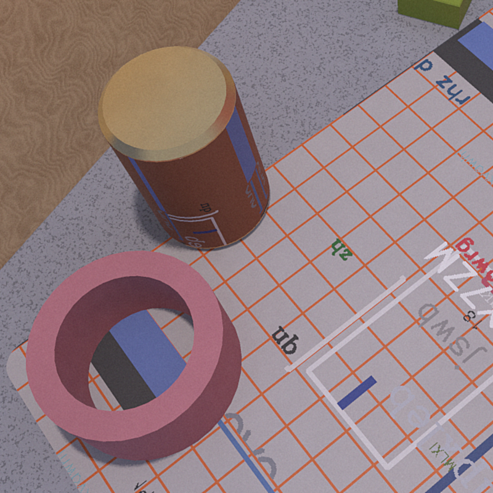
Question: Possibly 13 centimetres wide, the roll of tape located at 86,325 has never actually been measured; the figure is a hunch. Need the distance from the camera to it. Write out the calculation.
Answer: Actual size ≈ 11.6 cm
Edge pixels: (46, 300), (228, 406)
Size in pixels = √((228 − 46)² + (406 − 300)²) = 211 px
Focal length ≈ 800 px
Distance = focal length × actual size ÷ size in pixels = 800 × 11.6 ÷ 211 = 44.0 cm
